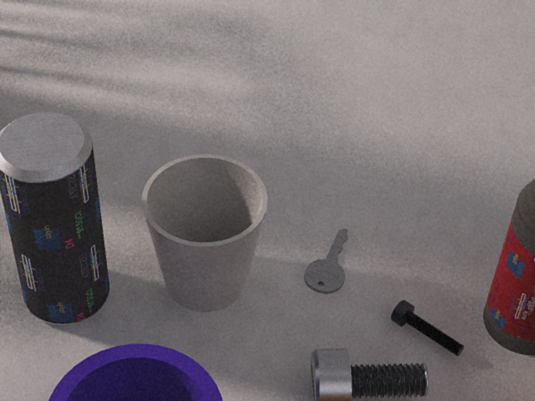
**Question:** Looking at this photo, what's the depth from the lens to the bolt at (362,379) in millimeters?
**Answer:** 609 mm.

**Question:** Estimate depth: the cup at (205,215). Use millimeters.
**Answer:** 680 mm.

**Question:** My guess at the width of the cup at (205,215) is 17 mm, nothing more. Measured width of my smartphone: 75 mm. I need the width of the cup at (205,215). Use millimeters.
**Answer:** 68 mm.

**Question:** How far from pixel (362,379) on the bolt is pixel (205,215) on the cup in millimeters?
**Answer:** 149 mm.

